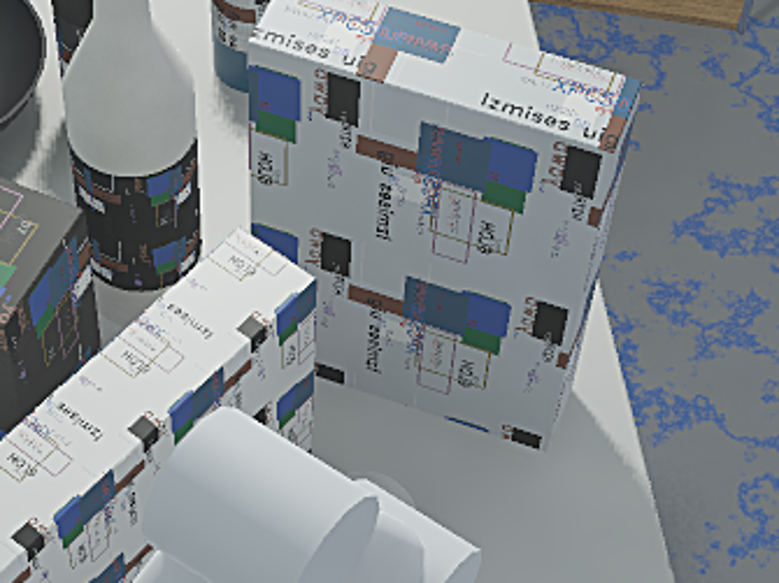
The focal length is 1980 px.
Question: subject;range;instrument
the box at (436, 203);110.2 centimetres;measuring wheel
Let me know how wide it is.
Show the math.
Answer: Distance = 110.2 cm (as stated)
Endpoints: (249, 164), (599, 267)
Span in the image = sqrt((599 - 249)^2 + (267 - 164)^2) = 365 px
True span = distance * span in the image / focal length = 110.2 * 365 / 1980 = 20.3 cm
